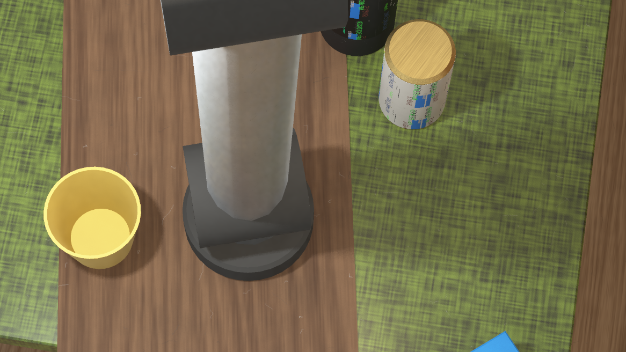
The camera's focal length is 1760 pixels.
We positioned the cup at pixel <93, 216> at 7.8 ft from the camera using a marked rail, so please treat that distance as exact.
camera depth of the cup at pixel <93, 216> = 7.8 ft.
